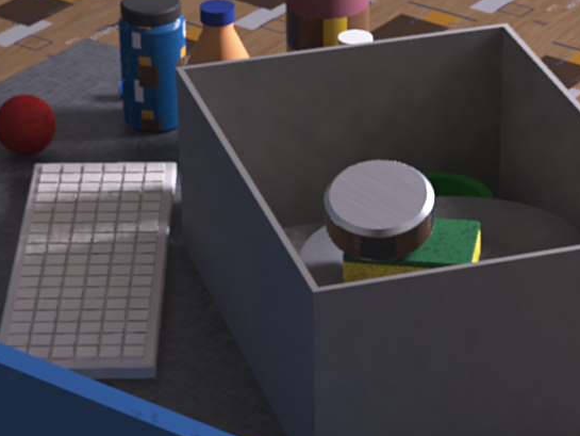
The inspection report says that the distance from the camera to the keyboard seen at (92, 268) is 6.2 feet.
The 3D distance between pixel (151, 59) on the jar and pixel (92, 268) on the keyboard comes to 0.8 feet.
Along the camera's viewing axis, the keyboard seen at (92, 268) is 6.2 feet out.
